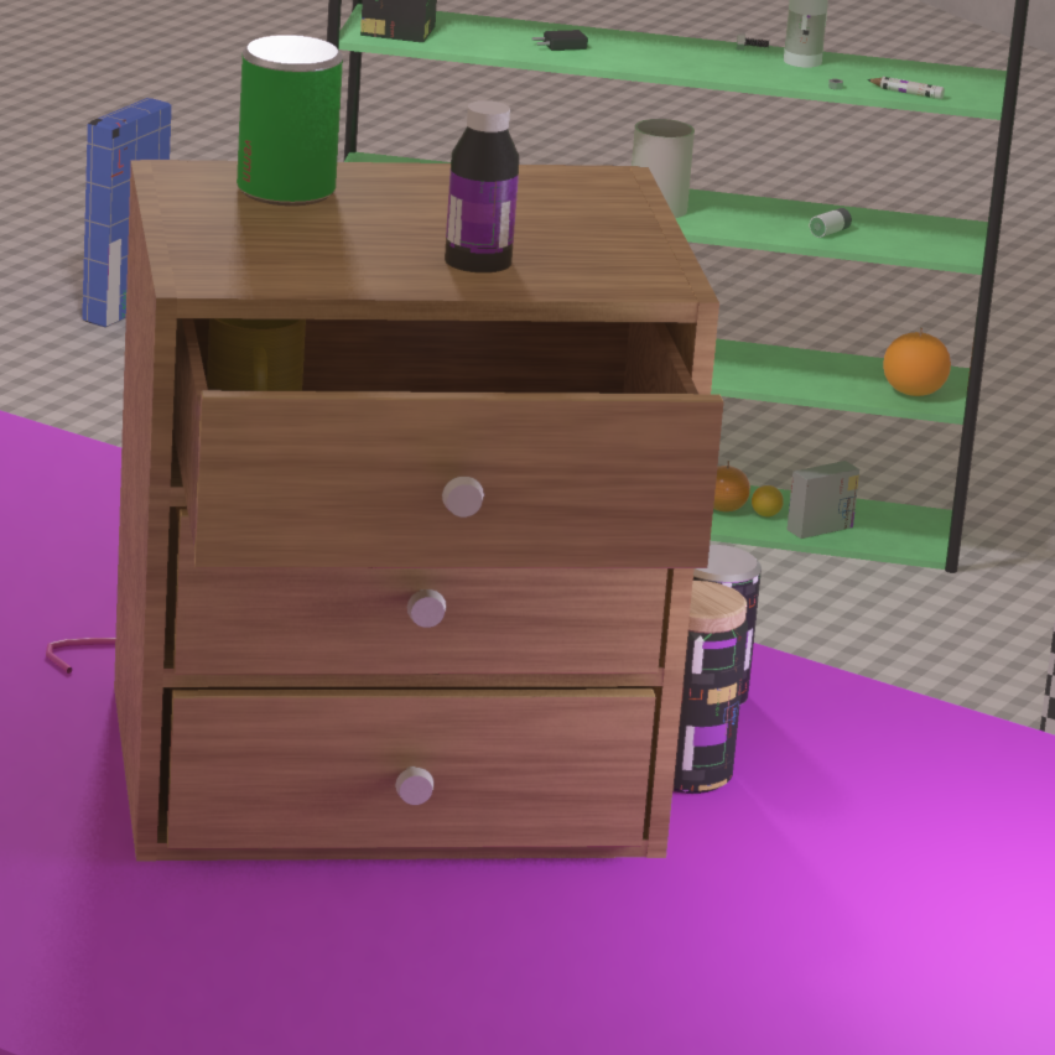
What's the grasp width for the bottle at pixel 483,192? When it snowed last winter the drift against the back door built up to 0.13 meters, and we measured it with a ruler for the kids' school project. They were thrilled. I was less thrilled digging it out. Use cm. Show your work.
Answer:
Depth ≈ 291.5 cm
Edges: (450, 184), (517, 189)
Apparent size = √((517 - 450)² + (189 - 184)²) = 67 px
Focal length ≈ 4120 px
Physical size = depth · apparent size / focal length = 291.5 · 67 / 4120 = 4.7 cm
